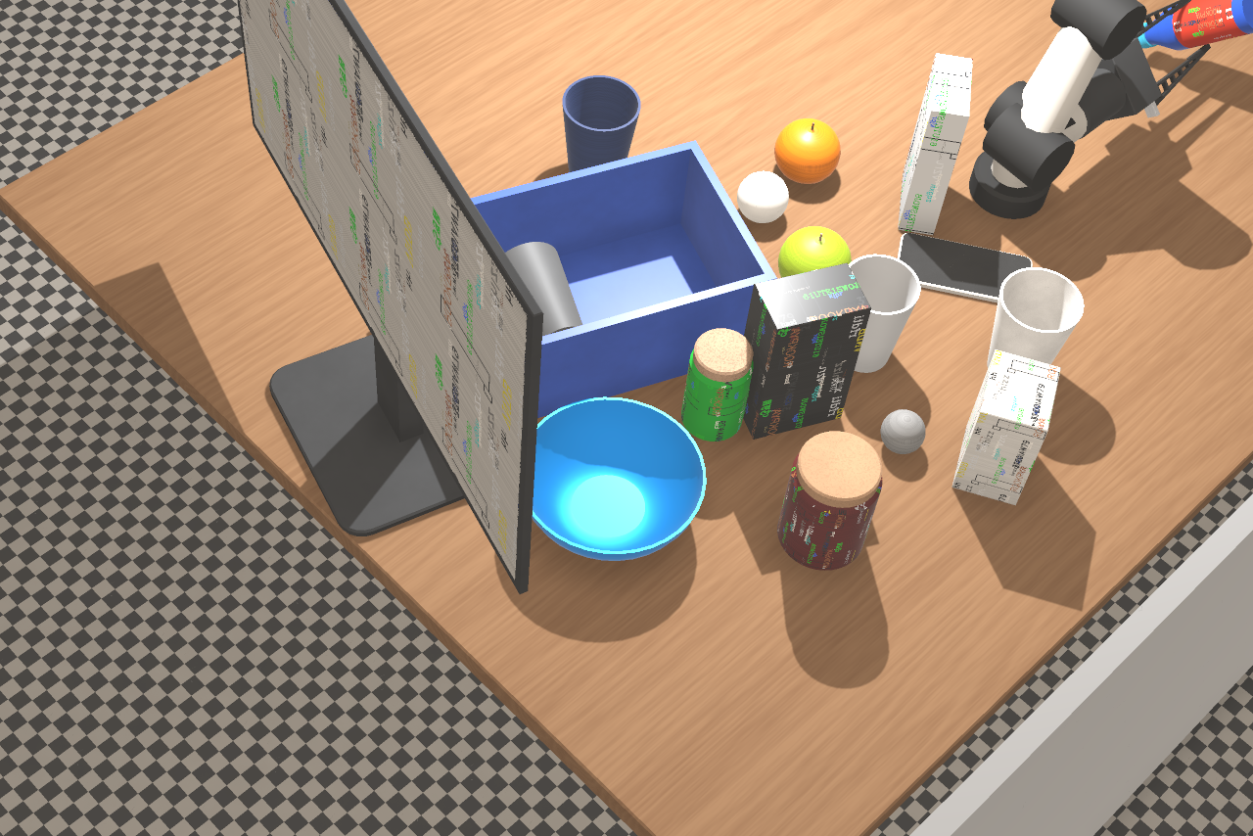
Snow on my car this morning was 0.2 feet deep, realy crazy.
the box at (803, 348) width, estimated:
0.3 feet
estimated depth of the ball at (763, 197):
6.6 feet
